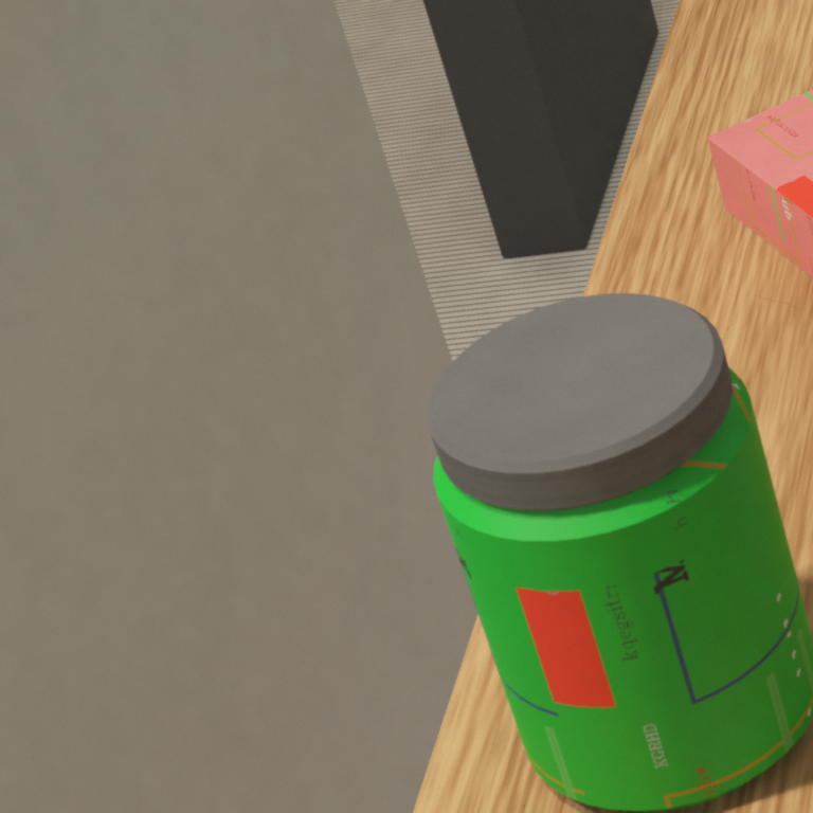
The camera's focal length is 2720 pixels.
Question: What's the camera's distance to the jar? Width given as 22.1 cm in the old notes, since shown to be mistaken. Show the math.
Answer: Physical size ≈ 8.1 cm
Edge pixels: (474, 603), (777, 503)
Size in pixels = √((777 − 474)² + (603 − 503)²) = 319 px
Distance from the camera = focal length × physical size / size in pixels = 2720 × 8.1 / 319 = 69.1 cm
